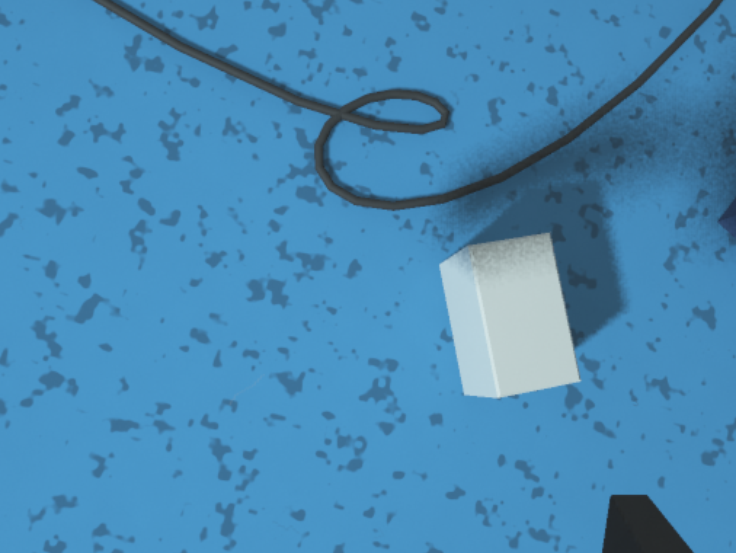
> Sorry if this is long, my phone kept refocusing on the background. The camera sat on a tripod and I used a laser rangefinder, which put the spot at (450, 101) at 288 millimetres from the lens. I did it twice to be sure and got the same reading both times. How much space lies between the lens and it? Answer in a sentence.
That's 288 millimetres.
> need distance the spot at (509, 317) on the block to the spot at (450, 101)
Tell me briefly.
102 millimetres
